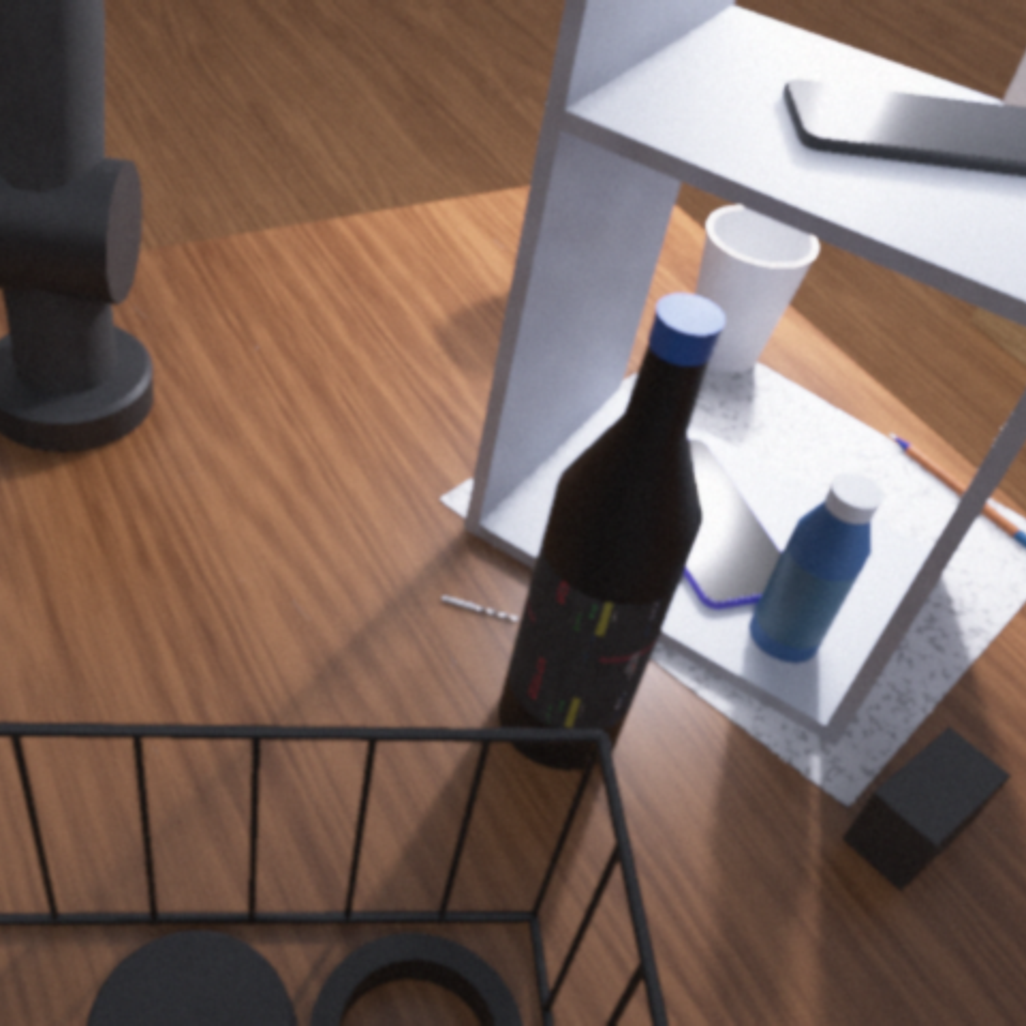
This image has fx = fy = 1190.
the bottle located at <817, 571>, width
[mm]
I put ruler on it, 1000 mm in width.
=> It looks closer to 45 mm, so I'd double-check that 1000 mm.
